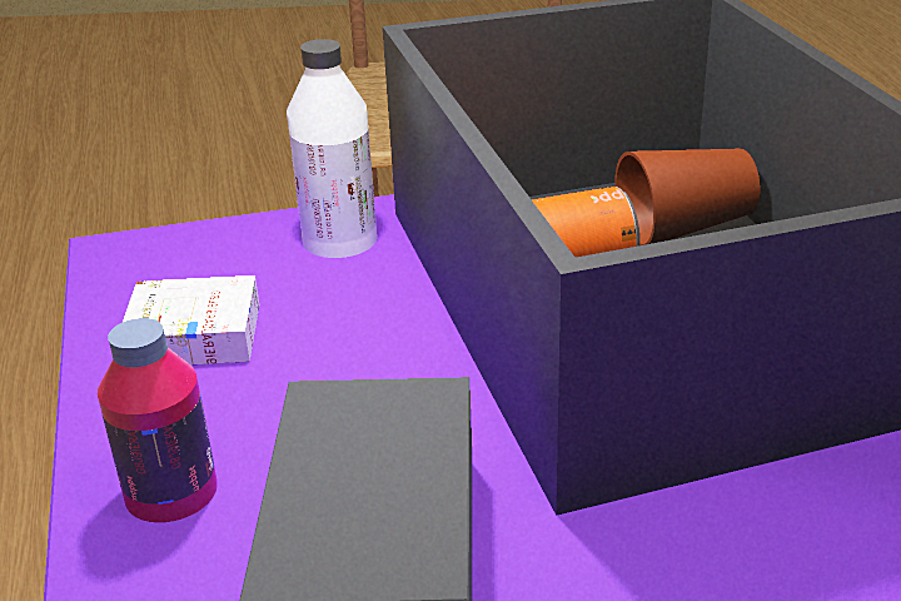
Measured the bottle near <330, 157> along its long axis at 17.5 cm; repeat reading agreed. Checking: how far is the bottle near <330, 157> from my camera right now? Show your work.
Physical size: about 17.5 cm (as stated)
Endpoints: (318, 39), (343, 257)
Size in the image = sqrt((343 - 318)^2 + (257 - 39)^2) = 219 px
Focal length: about 1140 px
Depth = focal length * physical size / size in the image = 1140 * 17.5 / 219 = 91.1 cm
